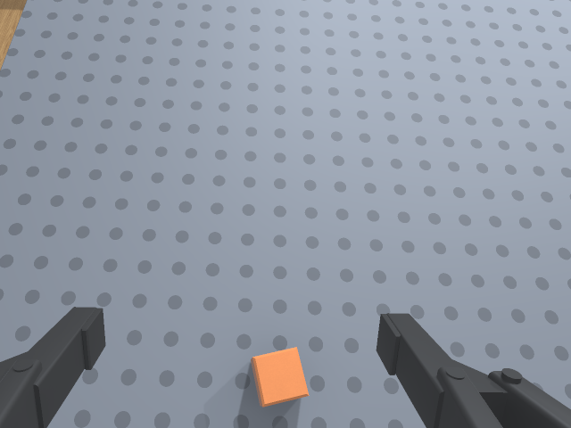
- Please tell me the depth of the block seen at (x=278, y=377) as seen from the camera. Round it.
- 22cm.
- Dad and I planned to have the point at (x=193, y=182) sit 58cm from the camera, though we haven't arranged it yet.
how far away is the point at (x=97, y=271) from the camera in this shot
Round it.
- 26cm.
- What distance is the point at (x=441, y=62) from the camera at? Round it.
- 38cm.
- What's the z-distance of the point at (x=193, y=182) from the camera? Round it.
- 29cm.
